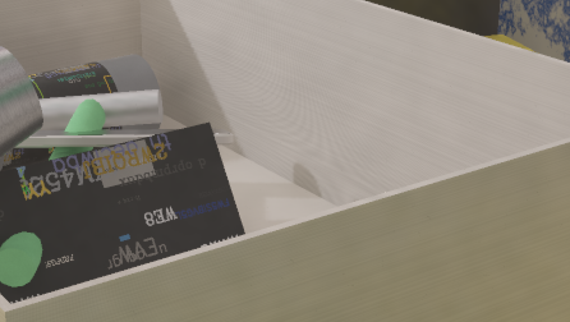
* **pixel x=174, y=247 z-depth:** 0.732 meters
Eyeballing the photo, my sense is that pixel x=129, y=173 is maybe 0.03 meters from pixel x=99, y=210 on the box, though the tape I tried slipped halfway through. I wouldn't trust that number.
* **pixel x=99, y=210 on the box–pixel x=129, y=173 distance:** 0.033 meters
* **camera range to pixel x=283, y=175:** 0.976 meters
